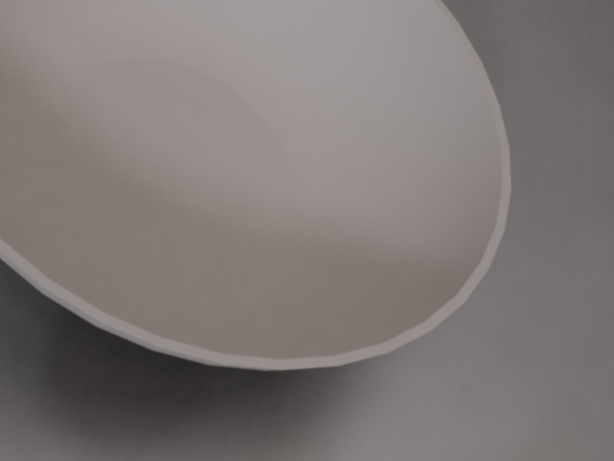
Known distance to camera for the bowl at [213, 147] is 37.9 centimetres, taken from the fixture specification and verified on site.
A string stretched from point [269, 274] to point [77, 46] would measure 7.6 centimetres.
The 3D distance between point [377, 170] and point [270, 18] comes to 5.1 centimetres.
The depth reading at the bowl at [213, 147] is 37.9 centimetres.
